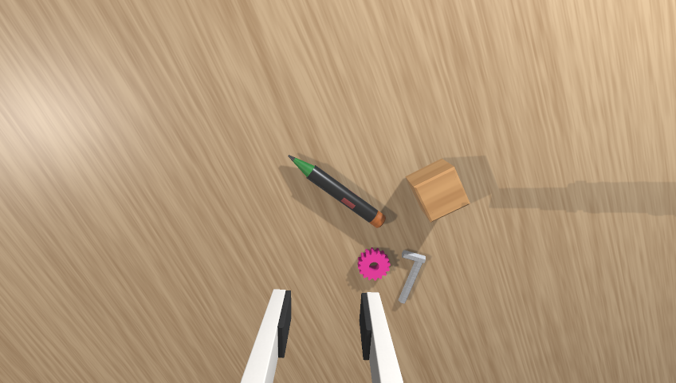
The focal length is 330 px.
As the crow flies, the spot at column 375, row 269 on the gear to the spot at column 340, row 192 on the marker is 7.1 cm.
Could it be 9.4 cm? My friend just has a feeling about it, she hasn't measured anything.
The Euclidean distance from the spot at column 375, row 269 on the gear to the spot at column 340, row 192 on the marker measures 7.1 cm.
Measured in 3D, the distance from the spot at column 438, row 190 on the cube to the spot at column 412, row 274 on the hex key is 8.1 cm.
